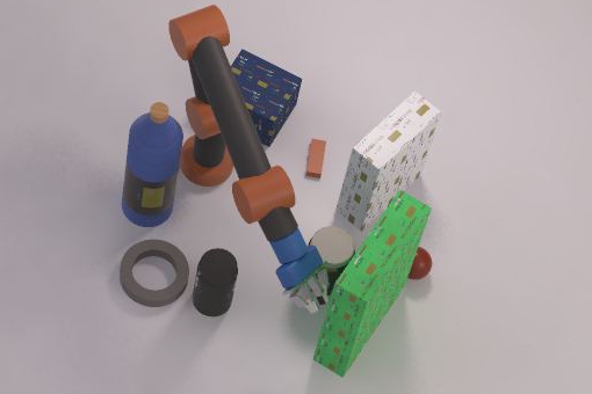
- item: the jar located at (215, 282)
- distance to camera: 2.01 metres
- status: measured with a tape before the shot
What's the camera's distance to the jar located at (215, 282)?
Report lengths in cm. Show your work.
Depth = 201.0 cm (as stated)
So the depth is 201.0 cm.
